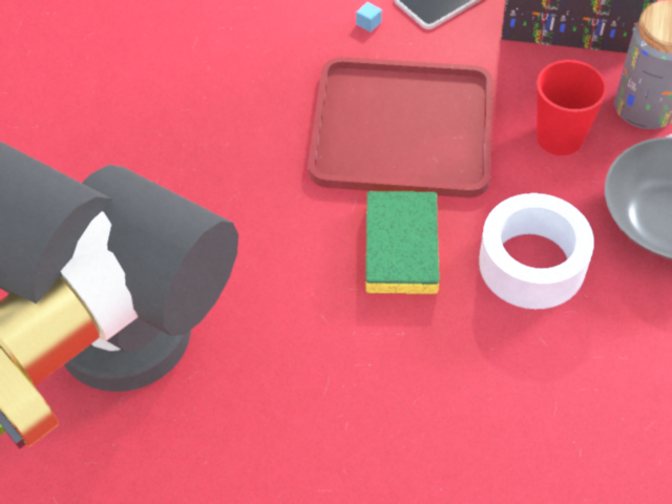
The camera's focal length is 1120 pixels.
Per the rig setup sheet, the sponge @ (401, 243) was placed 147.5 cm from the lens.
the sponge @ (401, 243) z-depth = 147.5 cm
